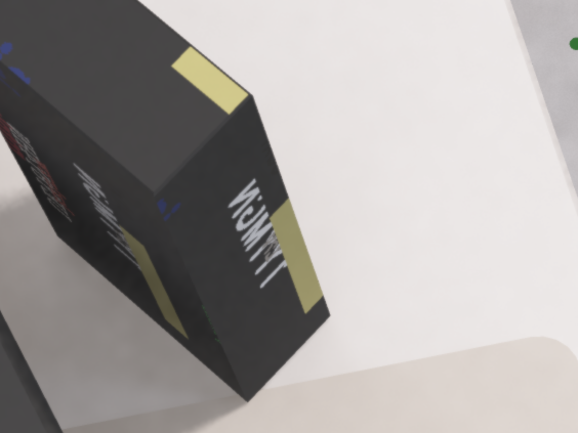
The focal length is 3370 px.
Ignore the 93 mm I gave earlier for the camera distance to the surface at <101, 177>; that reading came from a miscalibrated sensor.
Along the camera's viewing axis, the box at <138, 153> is 873 mm out.
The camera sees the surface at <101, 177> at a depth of 907 mm.
